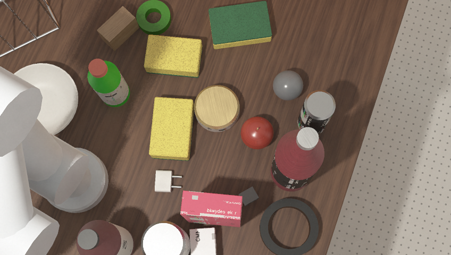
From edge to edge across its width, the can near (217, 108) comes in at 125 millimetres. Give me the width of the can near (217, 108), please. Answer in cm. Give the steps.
Physical size = 12.5 cm, as given
Answer: 12.5 cm
